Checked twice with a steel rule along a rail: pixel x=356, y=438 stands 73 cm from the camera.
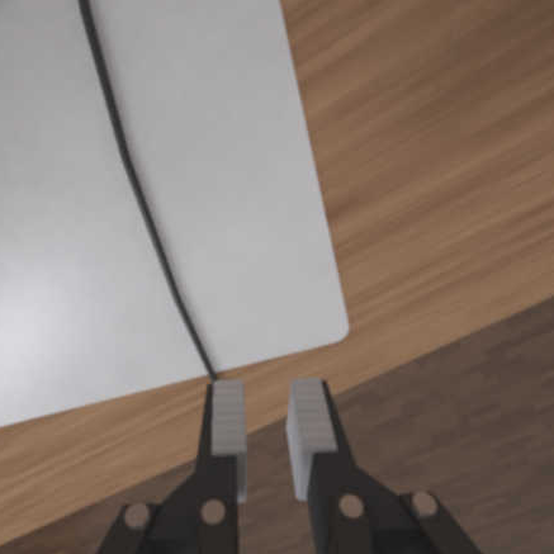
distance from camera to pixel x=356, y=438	73 cm
